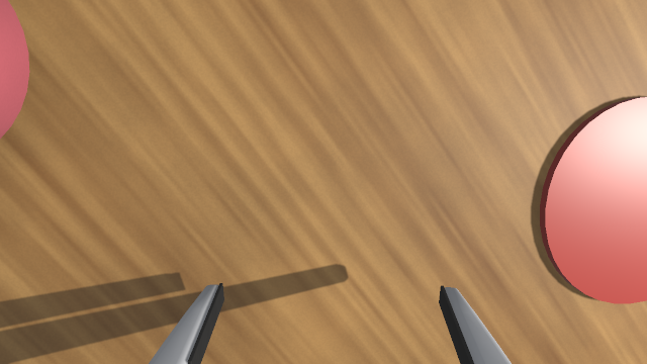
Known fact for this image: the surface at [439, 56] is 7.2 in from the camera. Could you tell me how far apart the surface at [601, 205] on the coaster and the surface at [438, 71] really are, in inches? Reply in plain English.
Straight line: 3.8 in.
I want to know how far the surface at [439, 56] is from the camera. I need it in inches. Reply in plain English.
According to the information above, 7.2 in.
